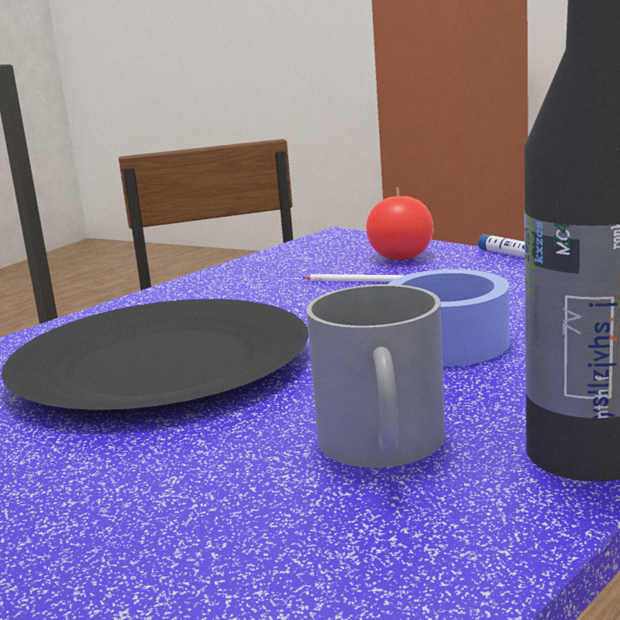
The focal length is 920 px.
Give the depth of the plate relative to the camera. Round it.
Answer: about 75 cm
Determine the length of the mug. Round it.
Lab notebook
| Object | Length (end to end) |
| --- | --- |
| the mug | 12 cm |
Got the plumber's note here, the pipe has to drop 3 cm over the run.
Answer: 12 cm
